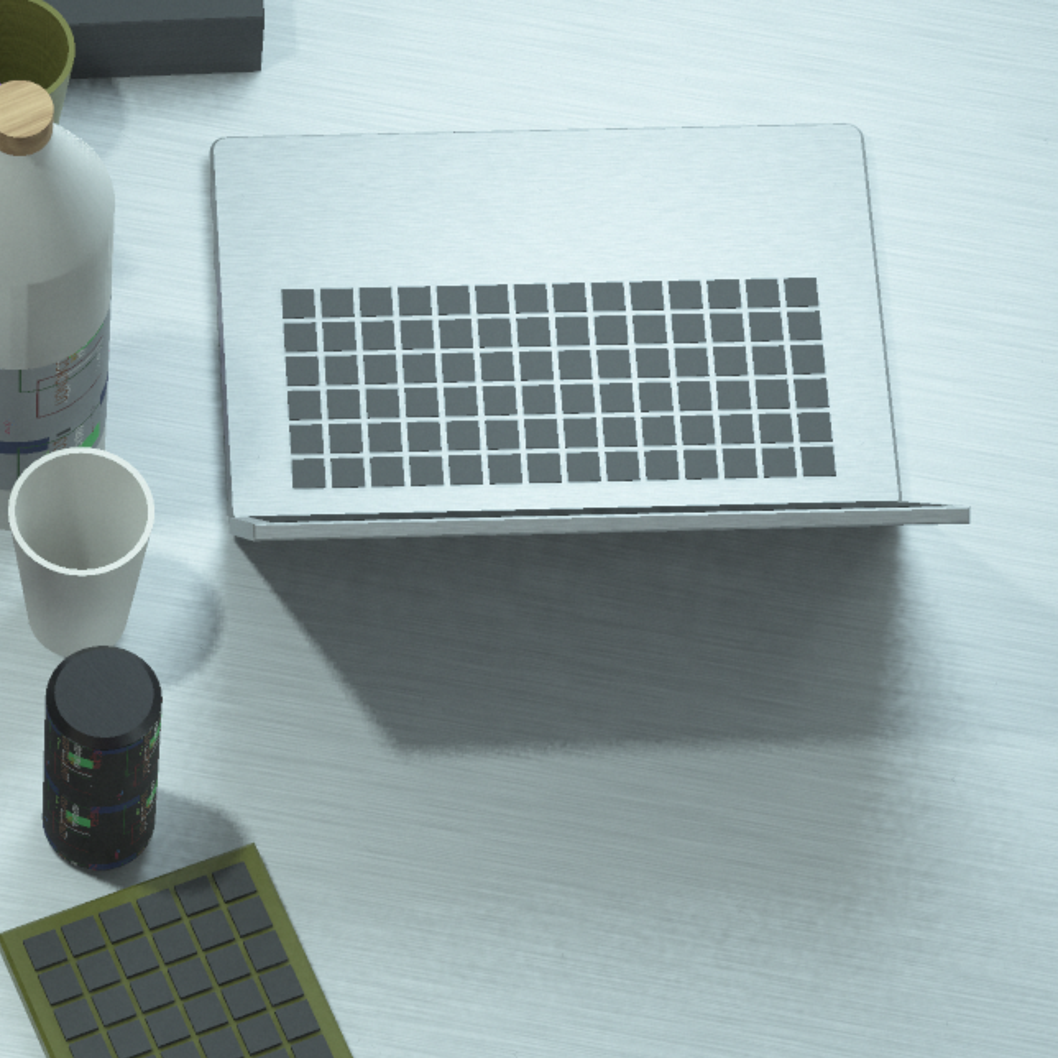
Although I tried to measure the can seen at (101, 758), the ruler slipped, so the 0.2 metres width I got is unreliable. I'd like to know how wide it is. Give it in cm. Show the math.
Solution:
Distance from the camera: about 313.2 cm
Edge pixels: (45, 756), (158, 759)
Span in the image = sqrt((158 - 45)^2 + (759 - 756)^2) = 113 px
Focal length: about 6870 px
True span = distance from the camera * span in the image / focal length = 313.2 * 113 / 6870 = 5.2 cm
